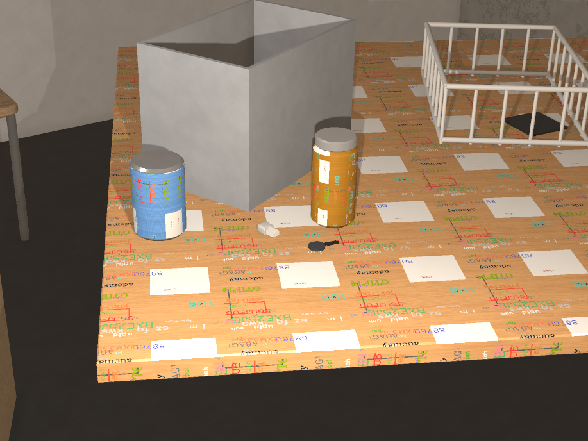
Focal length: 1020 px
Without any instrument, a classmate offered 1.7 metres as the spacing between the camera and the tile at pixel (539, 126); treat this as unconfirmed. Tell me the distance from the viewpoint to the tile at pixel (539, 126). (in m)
1.82 metres

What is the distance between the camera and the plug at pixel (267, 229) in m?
1.44 metres

